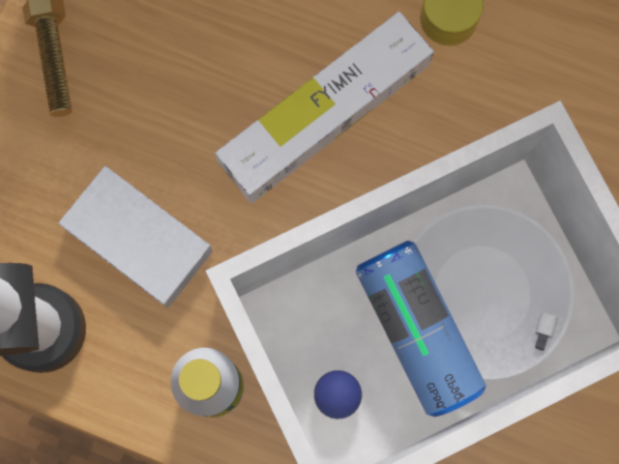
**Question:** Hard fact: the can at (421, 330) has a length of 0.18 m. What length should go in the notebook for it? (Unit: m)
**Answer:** It's 0.18 m long.

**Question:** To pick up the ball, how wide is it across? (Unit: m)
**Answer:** 0.05 m

